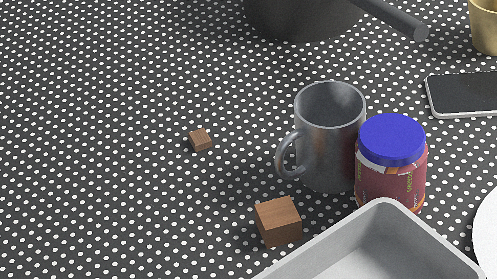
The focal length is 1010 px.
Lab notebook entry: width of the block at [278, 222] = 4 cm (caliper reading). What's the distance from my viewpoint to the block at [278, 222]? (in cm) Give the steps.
Real size = 4.0 cm, as given
Endpoints: (258, 227), (299, 216)
Apparent size = √((299 − 258)² + (227 − 216)²) = 42 px
Depth = focal length × real size ÷ apparent size = 1010 × 4.0 ÷ 42 = 96.2 cm
